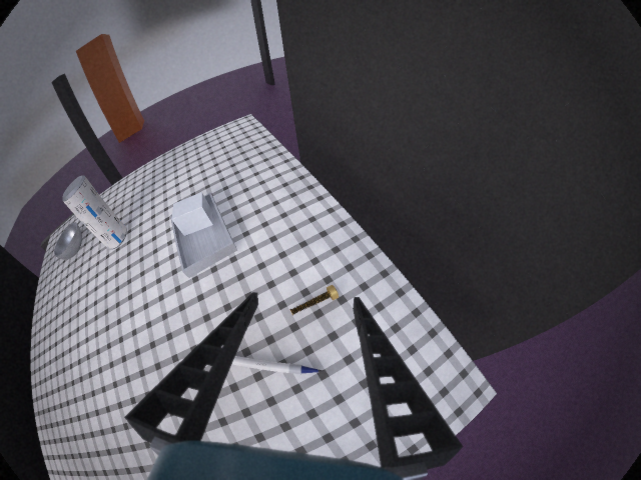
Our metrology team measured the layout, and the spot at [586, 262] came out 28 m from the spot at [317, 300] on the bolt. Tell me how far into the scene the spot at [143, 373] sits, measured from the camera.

Depth: 19.4 cm.

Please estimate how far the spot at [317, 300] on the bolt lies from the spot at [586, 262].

I think there's been a mix-up: it looks like 28.3 cm, not 28 m.

